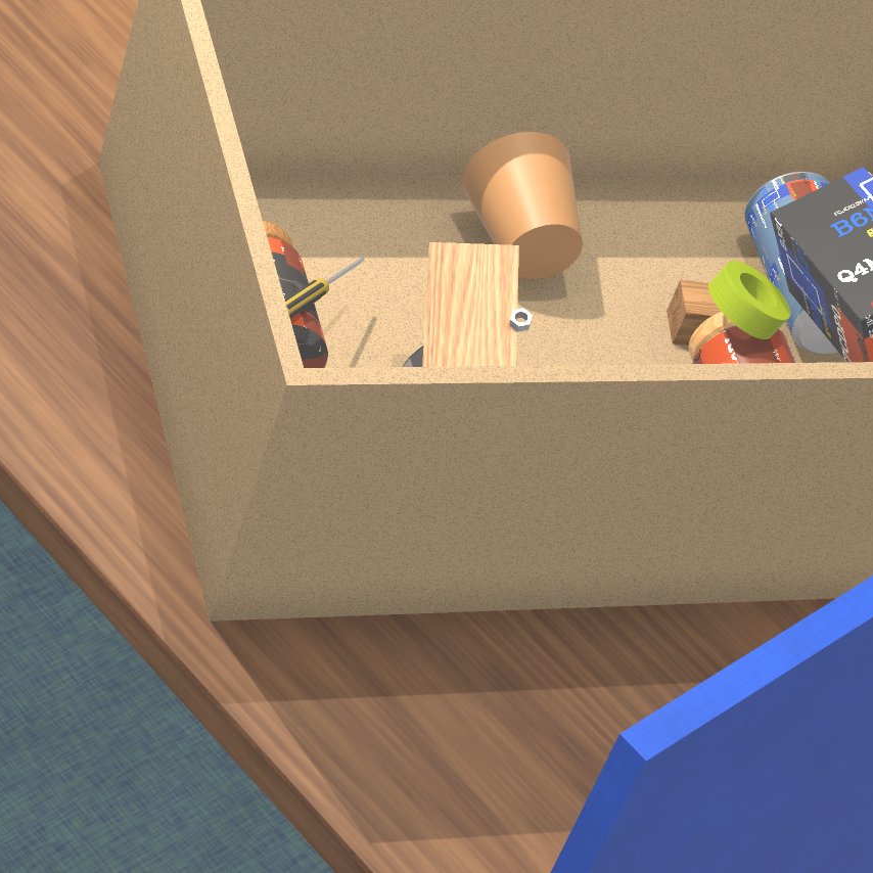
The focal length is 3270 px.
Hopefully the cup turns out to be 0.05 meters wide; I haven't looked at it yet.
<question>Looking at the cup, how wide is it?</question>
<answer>0.07 meters</answer>
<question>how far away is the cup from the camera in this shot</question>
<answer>2.23 meters</answer>
